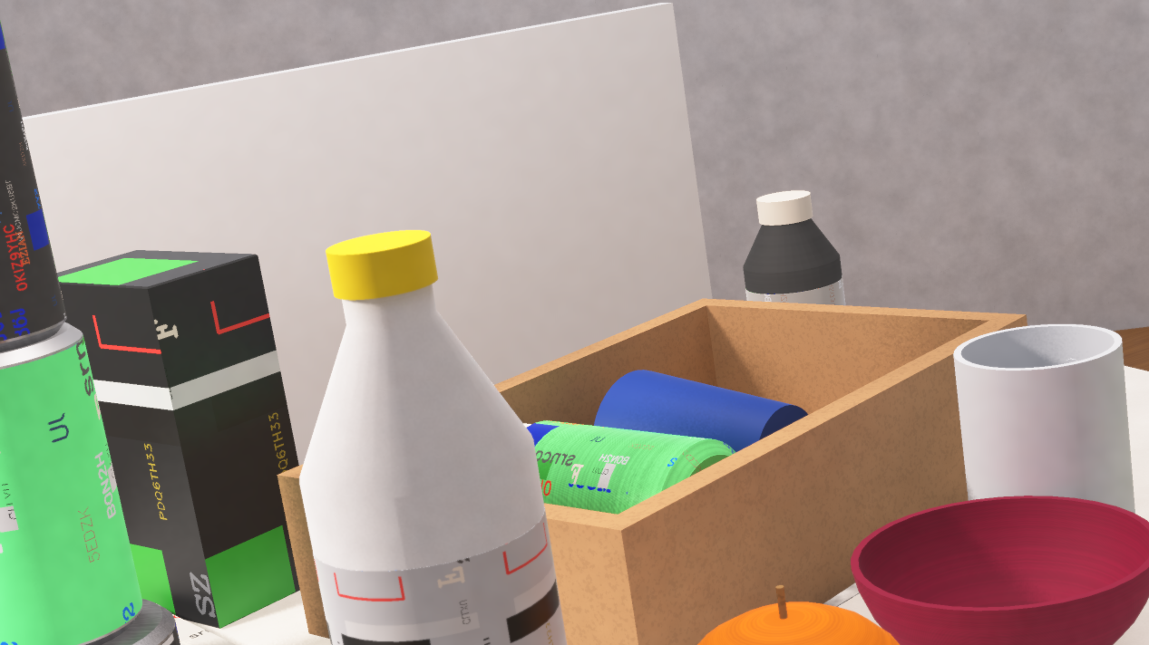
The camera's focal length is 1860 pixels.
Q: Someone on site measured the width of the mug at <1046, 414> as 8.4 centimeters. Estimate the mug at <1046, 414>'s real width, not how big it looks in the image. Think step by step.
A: Real size = 8.4 cm (from the question)
No estimate is needed, so the answer is 8.4 cm.
